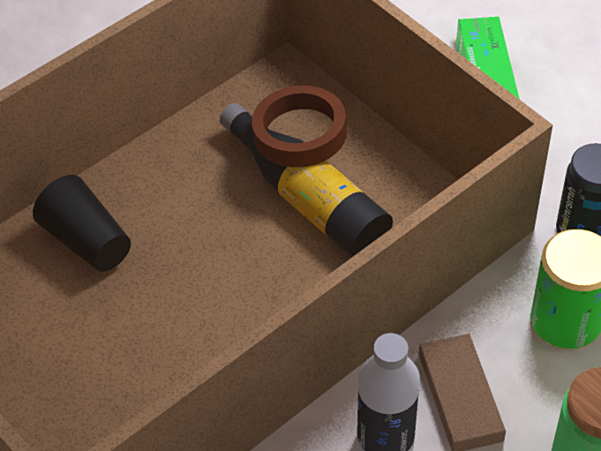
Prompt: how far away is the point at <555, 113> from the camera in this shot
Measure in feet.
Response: 5.5

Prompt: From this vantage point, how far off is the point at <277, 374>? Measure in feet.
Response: 4.5

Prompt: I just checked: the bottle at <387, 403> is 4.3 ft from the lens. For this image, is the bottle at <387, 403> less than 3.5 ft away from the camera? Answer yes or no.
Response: no

